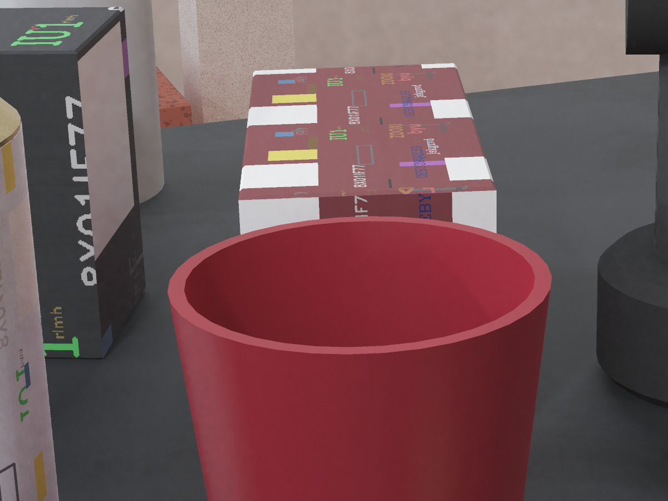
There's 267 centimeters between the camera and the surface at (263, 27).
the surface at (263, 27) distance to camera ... 267 centimeters.
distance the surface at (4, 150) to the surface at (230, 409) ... 7 centimeters.
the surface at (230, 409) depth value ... 31 centimeters.
